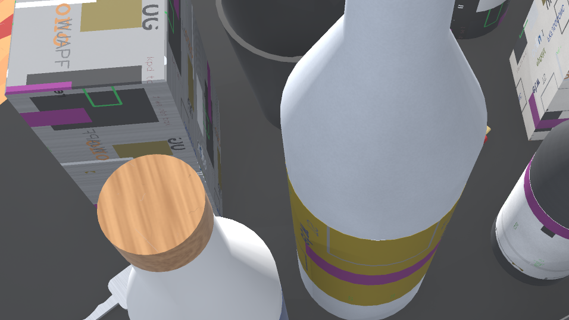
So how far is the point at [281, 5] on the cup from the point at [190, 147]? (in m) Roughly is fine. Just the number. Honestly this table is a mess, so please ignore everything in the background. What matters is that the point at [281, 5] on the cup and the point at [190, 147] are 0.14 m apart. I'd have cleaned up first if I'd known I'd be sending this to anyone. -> 0.14
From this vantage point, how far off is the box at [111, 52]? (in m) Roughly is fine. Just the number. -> 0.29
